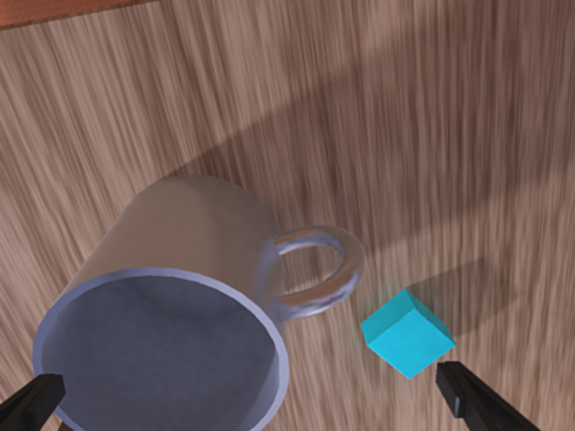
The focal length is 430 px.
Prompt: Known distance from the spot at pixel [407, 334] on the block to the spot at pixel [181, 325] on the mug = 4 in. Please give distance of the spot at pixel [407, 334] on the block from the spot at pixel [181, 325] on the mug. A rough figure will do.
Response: 4 in

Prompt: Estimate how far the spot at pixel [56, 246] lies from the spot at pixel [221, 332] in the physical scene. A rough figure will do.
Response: Approximately 3 in

